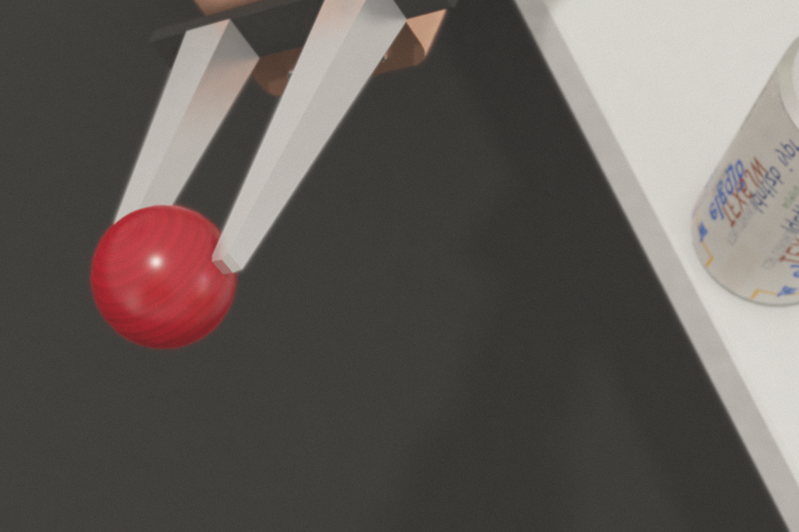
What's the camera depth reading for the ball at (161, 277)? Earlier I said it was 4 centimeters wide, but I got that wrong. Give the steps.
True size ≈ 3.4 cm
Edges: (96, 301), (211, 259)
Apparent size = sqrt((211 - 96)^2 + (301 - 259)^2) = 122 px
Focal length ≈ 1760 px
Depth = focal length * true size / apparent size = 1760 * 3.4 / 122 = 49.0 cm
